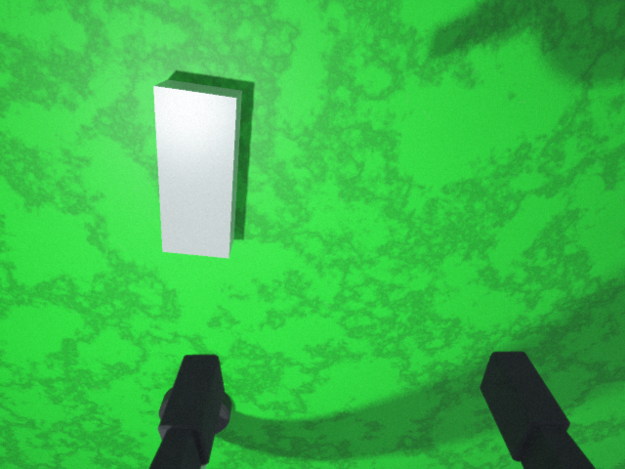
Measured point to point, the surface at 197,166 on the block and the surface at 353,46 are 15.6 cm apart.
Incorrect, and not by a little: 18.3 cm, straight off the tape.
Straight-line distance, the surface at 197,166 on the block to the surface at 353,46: 18.3 cm.
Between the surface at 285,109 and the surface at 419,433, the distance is 58.1 cm.
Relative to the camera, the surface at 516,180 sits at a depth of 42.2 cm.
